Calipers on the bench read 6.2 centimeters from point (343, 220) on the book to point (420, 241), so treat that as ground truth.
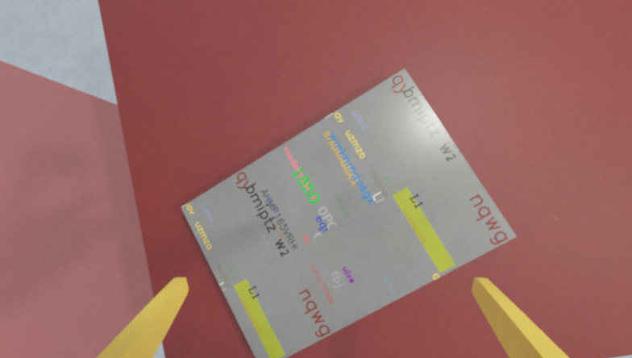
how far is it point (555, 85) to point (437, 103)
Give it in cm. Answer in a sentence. The vector from point (555, 85) to point (437, 103) has a length of 9.3 centimeters.
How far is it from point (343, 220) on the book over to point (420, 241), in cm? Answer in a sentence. Between point (343, 220) on the book and point (420, 241), the distance is 6.2 centimeters.
